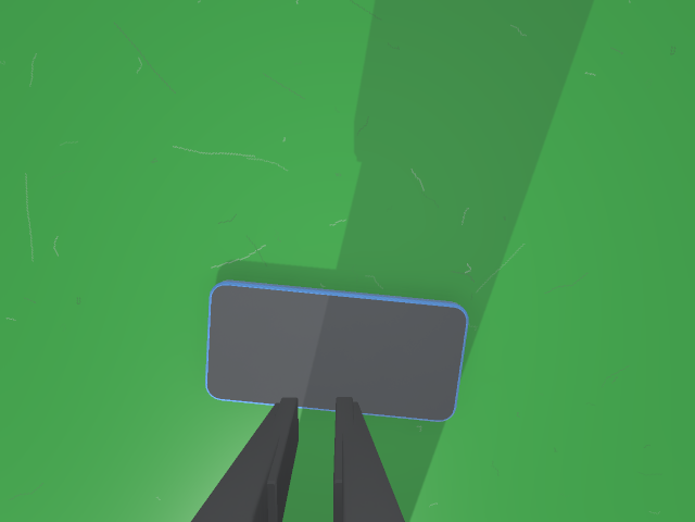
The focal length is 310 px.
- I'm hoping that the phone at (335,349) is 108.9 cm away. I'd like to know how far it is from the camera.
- approx. 19.1 cm
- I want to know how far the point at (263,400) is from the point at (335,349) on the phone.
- approx. 5.6 cm
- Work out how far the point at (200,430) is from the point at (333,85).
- approx. 23.2 cm
